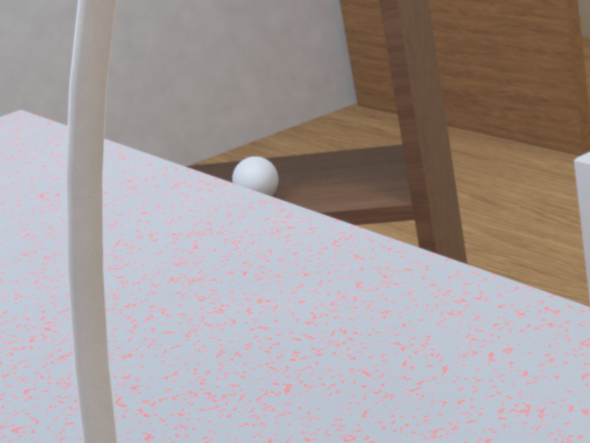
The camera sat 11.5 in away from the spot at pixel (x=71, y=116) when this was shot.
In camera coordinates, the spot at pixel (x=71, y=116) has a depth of 11.5 in.
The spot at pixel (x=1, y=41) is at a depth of 123.4 in.
